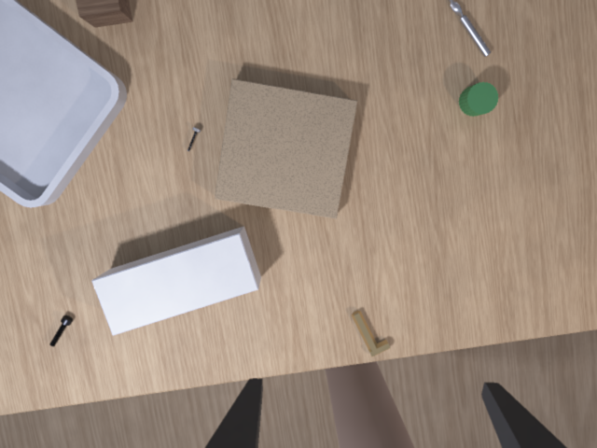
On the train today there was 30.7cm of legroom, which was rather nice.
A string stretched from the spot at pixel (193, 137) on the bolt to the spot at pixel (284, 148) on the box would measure 8cm.
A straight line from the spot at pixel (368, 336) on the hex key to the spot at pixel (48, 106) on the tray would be 34.1cm long.
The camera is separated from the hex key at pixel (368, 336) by 44.4cm.
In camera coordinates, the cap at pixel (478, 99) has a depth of 40.7cm.
